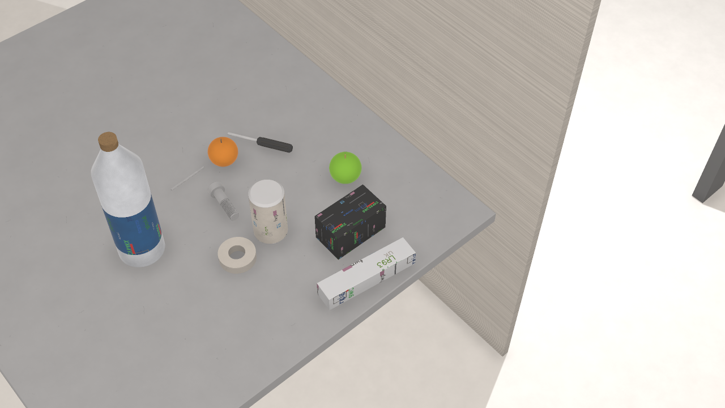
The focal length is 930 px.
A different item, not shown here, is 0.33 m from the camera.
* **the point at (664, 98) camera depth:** 3.05 m
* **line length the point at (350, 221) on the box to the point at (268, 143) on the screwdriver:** 0.3 m
